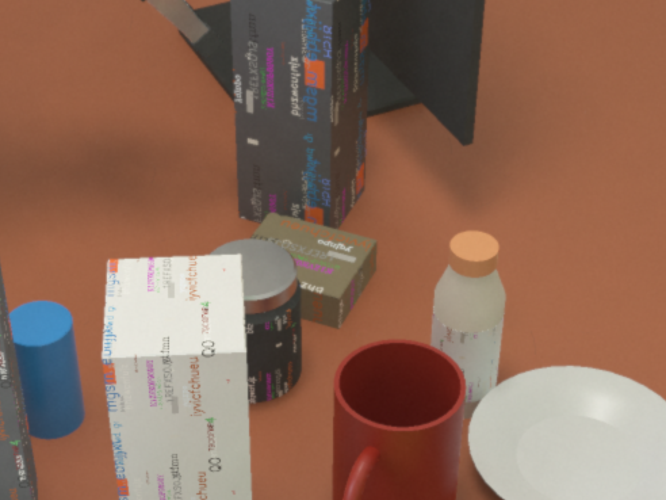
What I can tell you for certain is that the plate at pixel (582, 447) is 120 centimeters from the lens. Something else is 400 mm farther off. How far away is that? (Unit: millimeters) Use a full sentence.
Going by the figure you gave, it's 1600 mm.
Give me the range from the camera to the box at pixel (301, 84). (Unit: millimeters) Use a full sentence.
The camera sees the box at pixel (301, 84) at a depth of 1316 mm.
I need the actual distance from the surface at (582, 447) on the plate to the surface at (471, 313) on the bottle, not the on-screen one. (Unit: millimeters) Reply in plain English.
Straight-line distance, the surface at (582, 447) on the plate to the surface at (471, 313) on the bottle: 150 mm.
